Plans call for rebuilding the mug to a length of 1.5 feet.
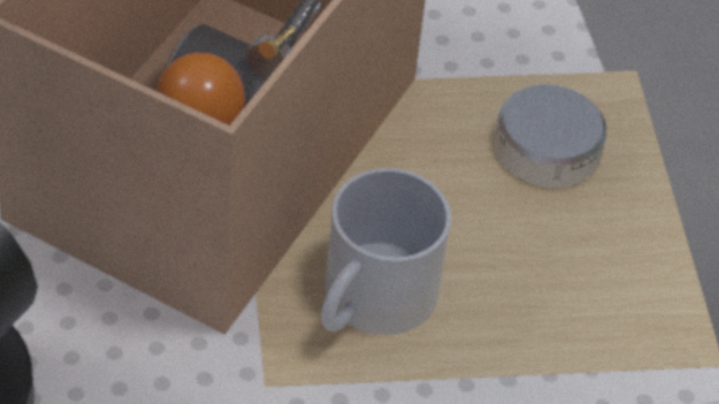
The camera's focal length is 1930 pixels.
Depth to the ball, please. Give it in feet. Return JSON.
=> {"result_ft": 4.6}
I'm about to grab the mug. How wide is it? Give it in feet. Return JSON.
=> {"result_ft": 0.3}
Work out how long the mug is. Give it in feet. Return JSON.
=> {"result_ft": 0.4}
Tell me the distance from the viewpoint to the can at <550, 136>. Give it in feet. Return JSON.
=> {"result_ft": 4.9}
